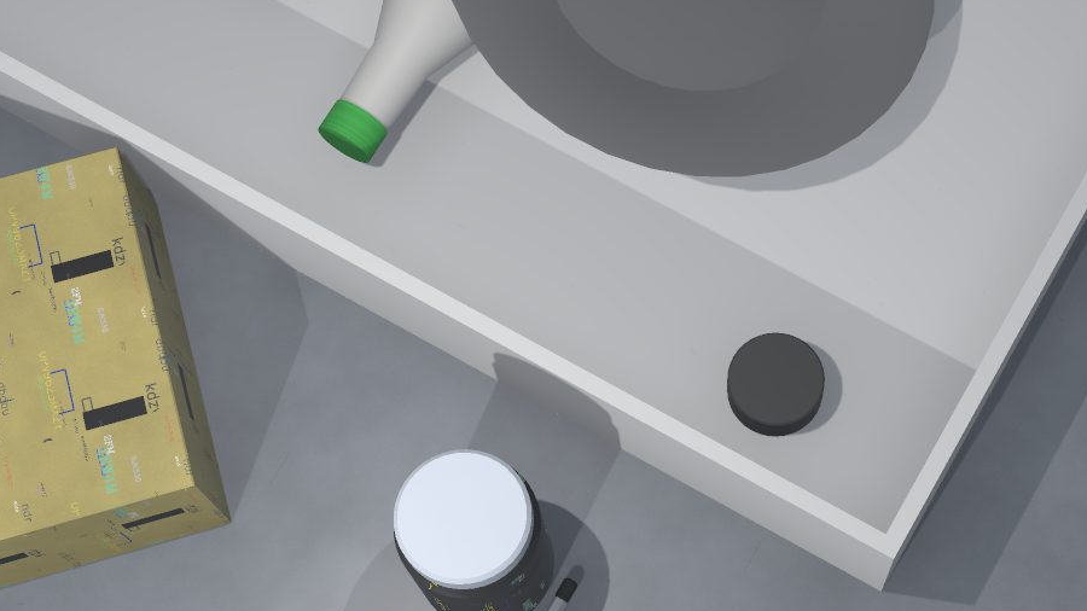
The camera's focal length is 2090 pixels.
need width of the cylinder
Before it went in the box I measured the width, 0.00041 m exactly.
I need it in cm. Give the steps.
0.00041 m can't be right, so I'll go by the picture.
Distance ~ 101.8 cm
Opposite edges: (727, 385), (824, 385)
Apparent size = 824 - 727 = 97 px
Physical size = distance * apparent size / focal length = 101.8 * 97 / 2090 = 4.7 cm
